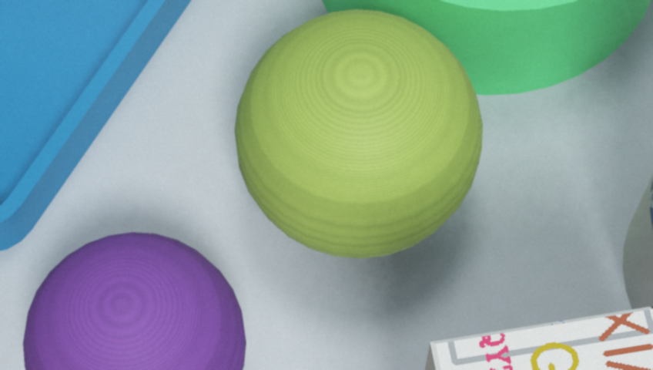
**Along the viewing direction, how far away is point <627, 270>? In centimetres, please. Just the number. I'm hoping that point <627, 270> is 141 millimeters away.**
41.7

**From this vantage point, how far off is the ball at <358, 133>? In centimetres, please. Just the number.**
37

